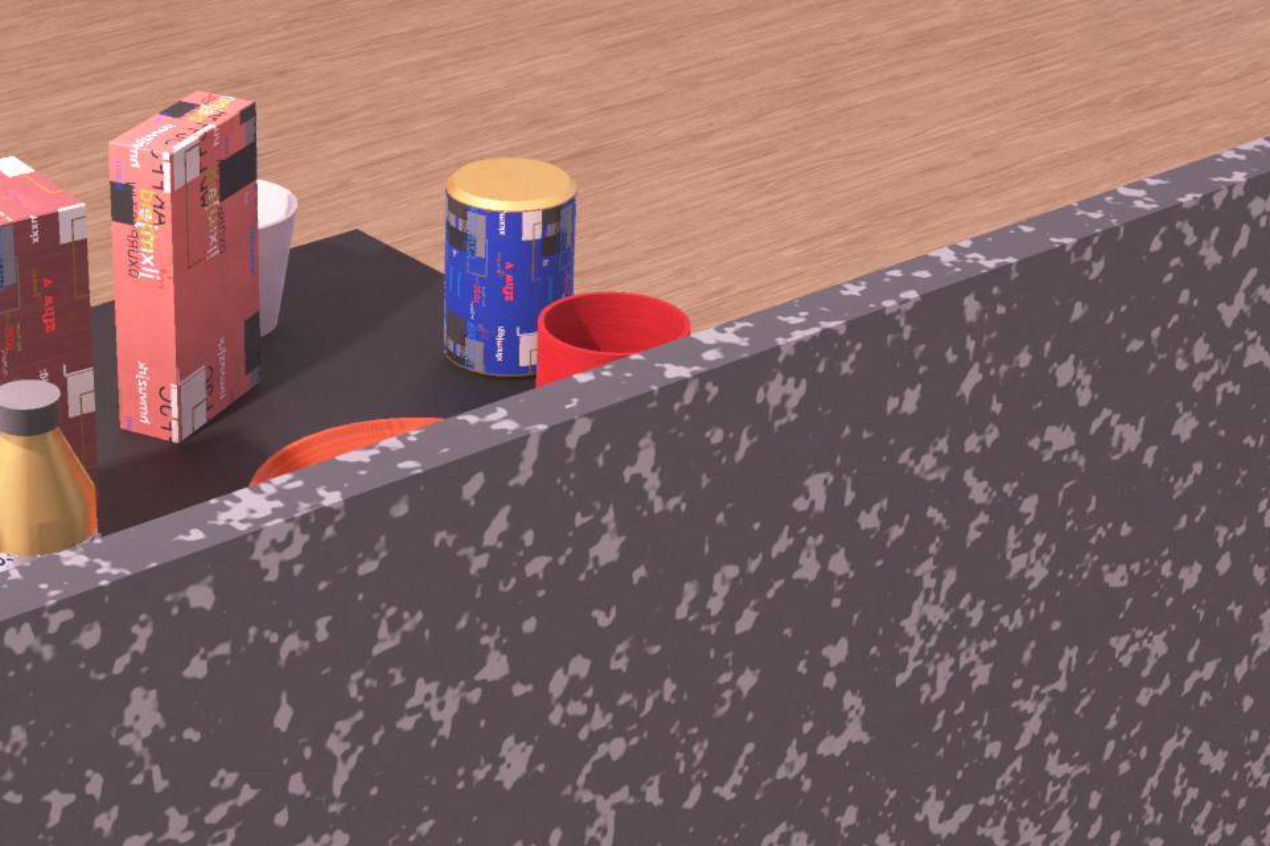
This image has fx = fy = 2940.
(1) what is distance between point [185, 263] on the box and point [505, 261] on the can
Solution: 0.6 feet
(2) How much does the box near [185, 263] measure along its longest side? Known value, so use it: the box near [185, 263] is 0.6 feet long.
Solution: 0.6 feet
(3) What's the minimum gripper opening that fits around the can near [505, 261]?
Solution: 0.2 feet
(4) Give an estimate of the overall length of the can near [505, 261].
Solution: 0.4 feet
